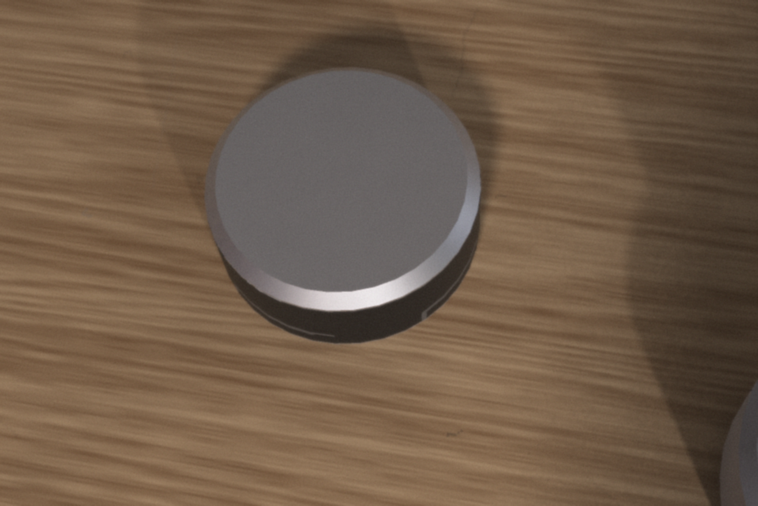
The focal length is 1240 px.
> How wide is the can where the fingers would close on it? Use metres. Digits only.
0.083
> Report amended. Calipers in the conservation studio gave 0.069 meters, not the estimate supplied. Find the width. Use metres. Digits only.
0.069
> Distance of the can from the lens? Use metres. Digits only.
0.308
